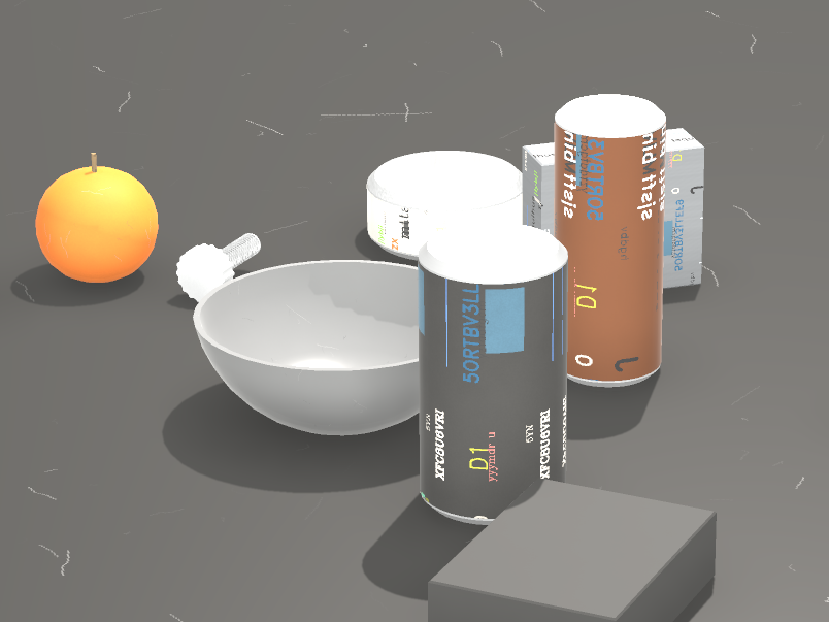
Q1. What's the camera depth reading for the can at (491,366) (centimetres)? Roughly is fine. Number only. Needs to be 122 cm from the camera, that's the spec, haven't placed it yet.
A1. 157

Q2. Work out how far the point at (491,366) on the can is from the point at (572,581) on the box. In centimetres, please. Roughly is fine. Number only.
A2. 13

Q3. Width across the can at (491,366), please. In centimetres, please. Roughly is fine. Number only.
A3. 7

